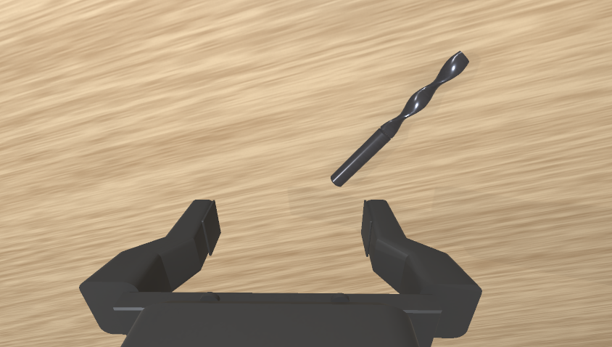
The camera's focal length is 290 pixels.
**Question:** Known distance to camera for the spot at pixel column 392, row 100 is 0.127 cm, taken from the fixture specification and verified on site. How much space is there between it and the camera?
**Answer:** That 0.127 cm doesn't fit this picture. I'd estimate 0.127 m.

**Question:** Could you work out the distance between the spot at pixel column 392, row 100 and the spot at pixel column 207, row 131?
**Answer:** 0.084 m

